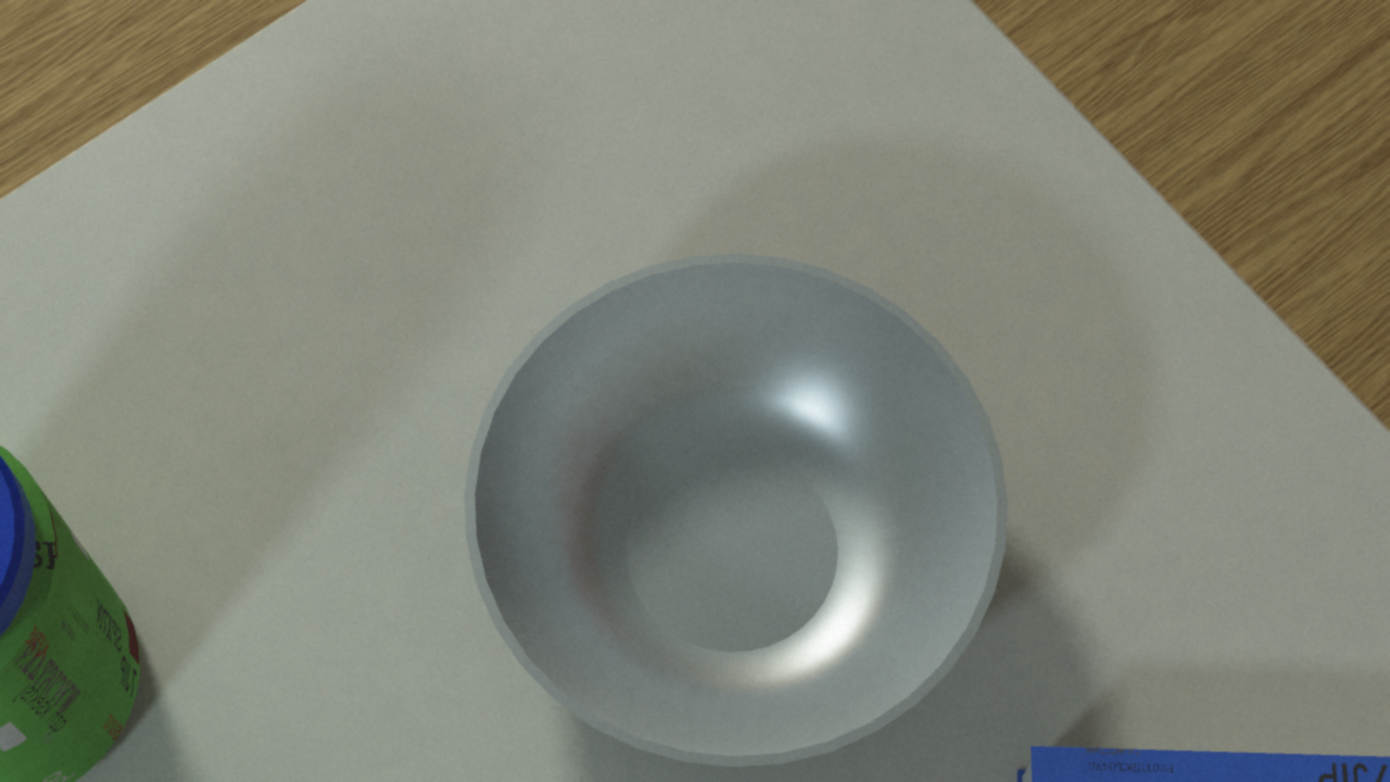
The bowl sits 71.6 cm from the camera.
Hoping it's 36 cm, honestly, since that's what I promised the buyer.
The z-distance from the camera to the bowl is 71.6 cm.
